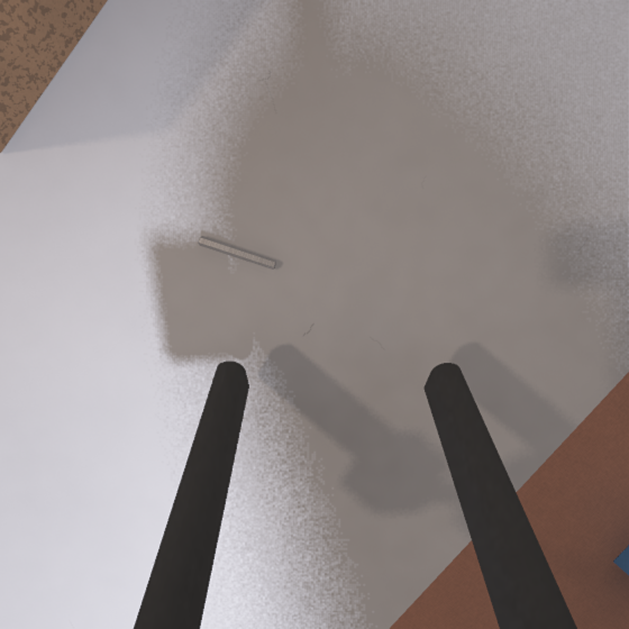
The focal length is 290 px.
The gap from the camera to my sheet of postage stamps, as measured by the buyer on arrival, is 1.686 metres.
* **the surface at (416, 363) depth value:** 0.159 metres
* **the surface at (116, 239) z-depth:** 0.143 metres
